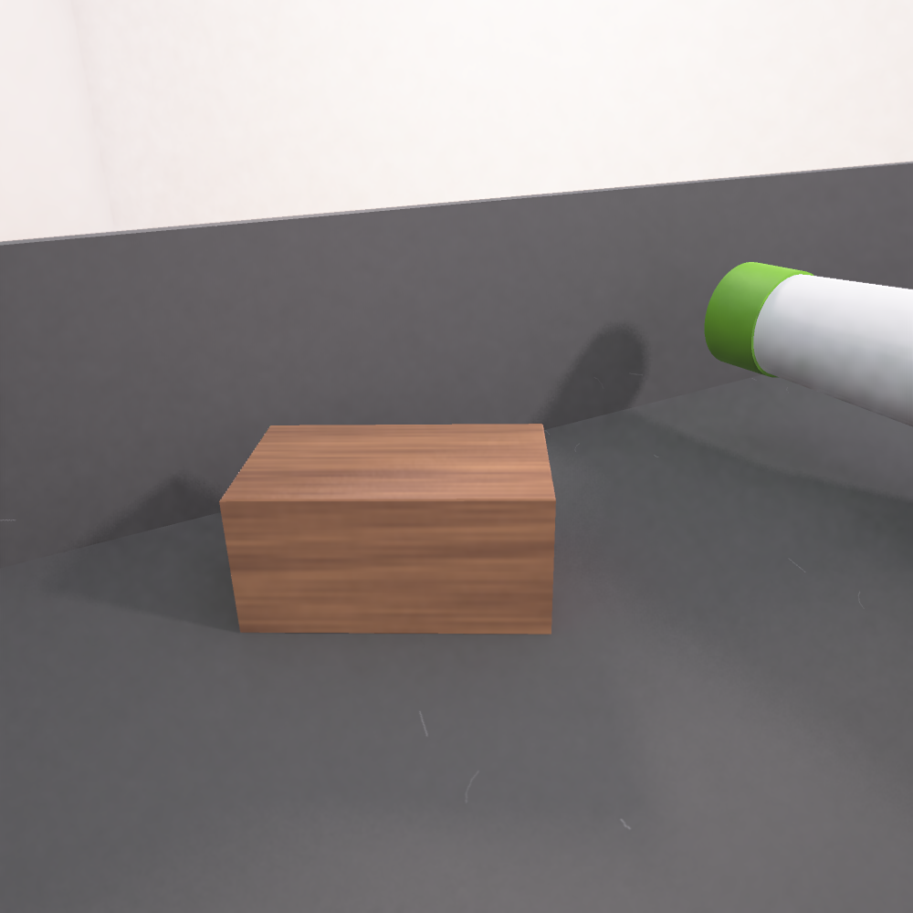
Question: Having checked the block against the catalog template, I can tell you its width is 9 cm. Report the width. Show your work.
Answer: Real size = 9.0 cm (from the question)
So the width is 9.0 cm.
